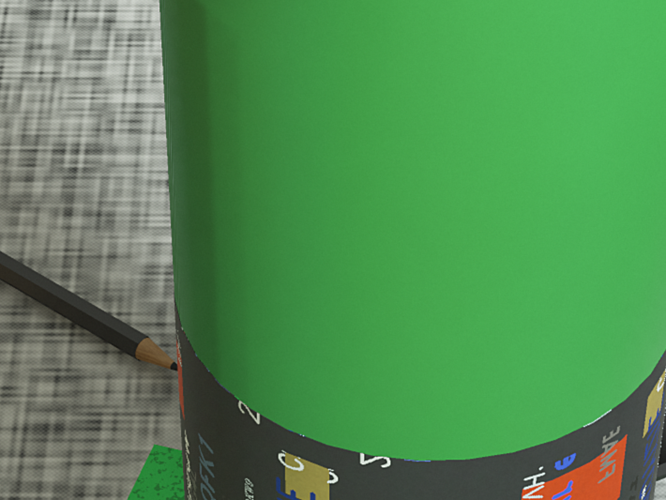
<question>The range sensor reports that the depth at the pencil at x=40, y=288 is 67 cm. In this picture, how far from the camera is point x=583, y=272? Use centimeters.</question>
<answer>around 40 cm</answer>
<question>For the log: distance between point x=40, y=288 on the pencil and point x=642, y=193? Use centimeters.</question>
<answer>around 30 cm</answer>
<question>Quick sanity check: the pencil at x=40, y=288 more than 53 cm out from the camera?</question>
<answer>yes</answer>
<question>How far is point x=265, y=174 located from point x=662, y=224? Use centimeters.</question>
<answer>around 7 cm</answer>
